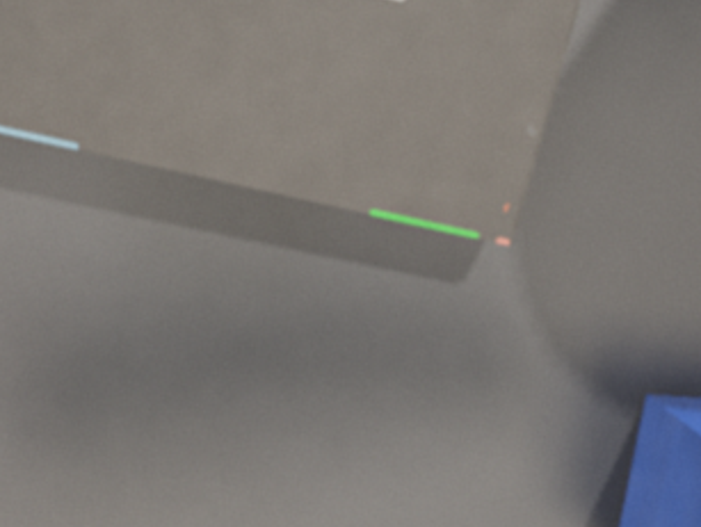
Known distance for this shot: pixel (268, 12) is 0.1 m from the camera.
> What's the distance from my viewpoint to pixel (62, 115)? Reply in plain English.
Pixel (62, 115) sits 0.099 m from the camera.
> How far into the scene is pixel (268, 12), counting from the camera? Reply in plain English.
Measured from the camera, pixel (268, 12) is 0.1 m away.
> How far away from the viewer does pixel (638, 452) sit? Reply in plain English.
The camera is separated from pixel (638, 452) by 0.128 m.
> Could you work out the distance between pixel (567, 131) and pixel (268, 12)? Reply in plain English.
In the real scene, pixel (567, 131) and pixel (268, 12) are separated by 0.043 m, point to point.
